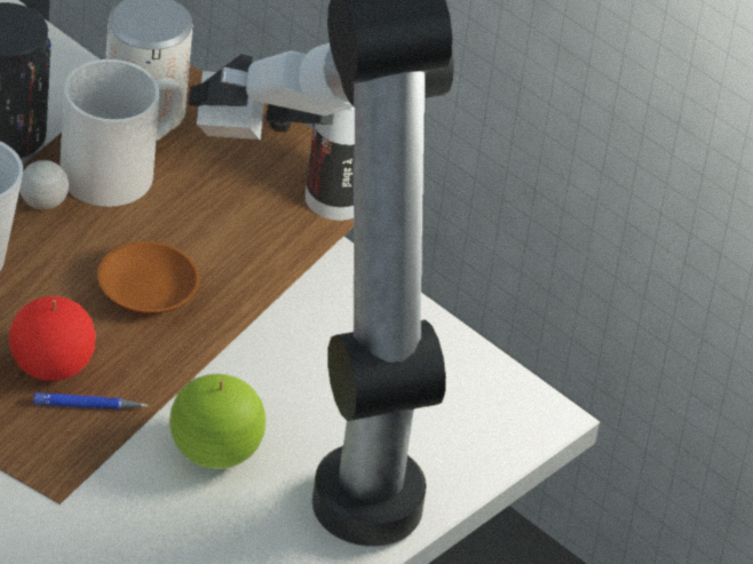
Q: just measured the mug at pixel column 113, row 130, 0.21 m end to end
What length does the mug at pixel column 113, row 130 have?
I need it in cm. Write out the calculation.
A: Real size = 21.0 cm (from the question)
No estimate is needed, so the answer is 21.0 cm.
